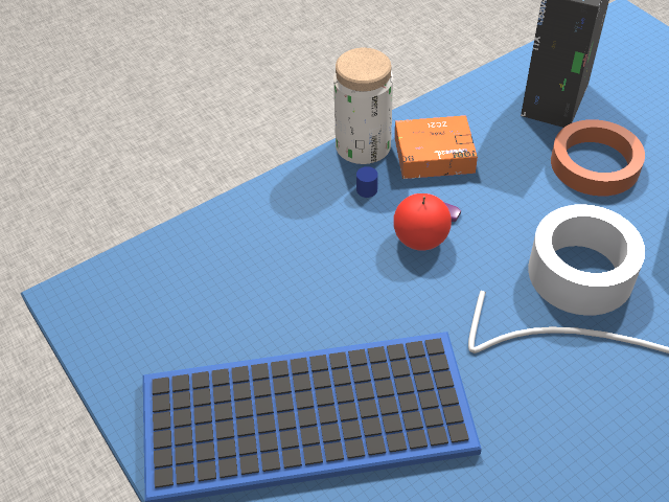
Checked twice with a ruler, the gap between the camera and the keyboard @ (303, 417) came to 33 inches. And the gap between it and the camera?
33 inches
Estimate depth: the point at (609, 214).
37.4 inches
